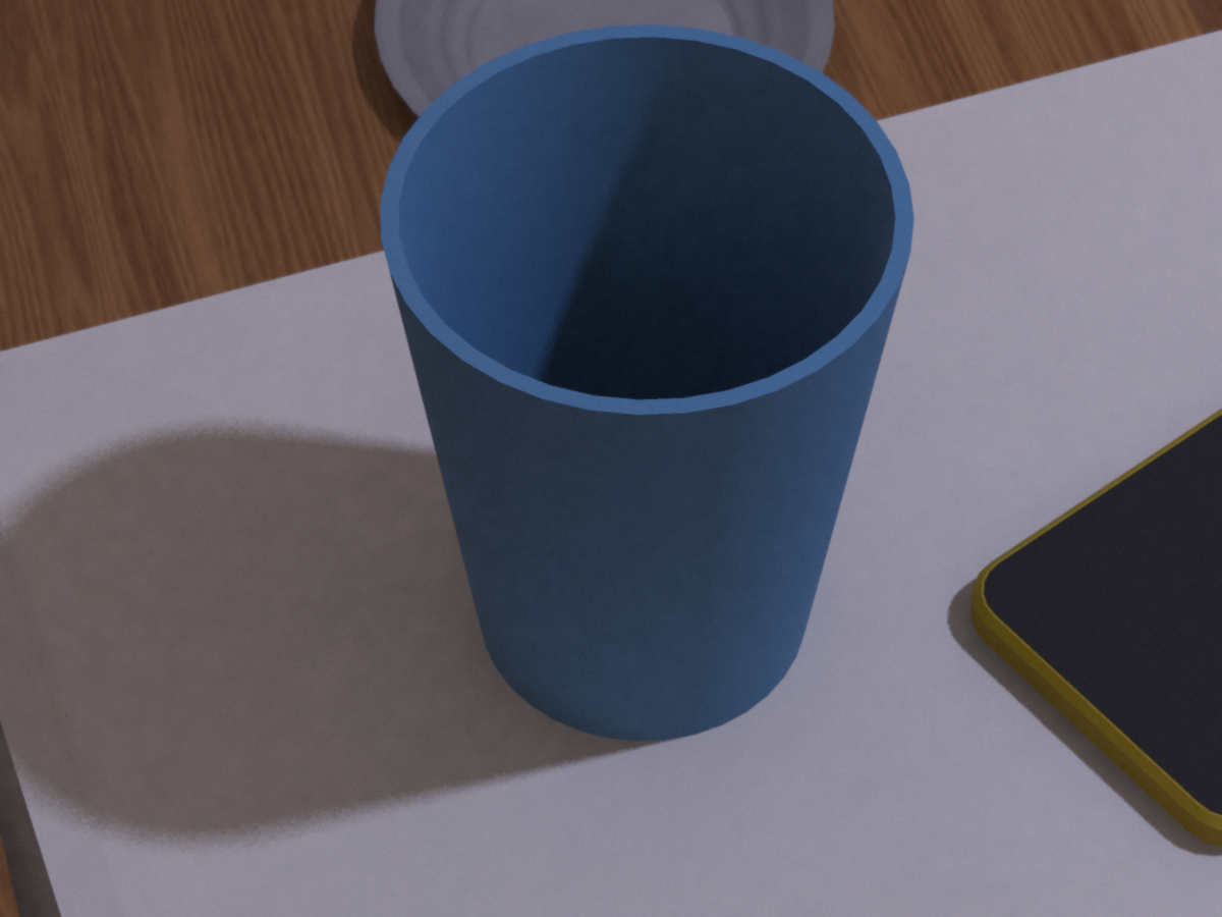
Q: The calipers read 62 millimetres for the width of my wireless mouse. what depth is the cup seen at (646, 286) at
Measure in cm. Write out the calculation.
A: True size ≈ 8.0 cm
Opposite edges: (431, 434), (892, 316)
Size in the image = √((892 − 431)² + (434 − 316)²) = 476 px
Focal length ≈ 3660 px
Depth = focal length × true size ÷ size in the image = 3660 × 8.0 ÷ 476 = 61.5 cm
